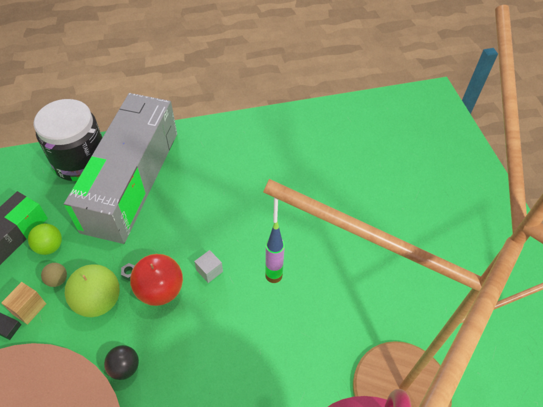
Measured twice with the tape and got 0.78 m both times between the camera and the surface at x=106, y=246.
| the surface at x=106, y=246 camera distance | 0.78 m. |
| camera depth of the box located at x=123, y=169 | 0.76 m. |
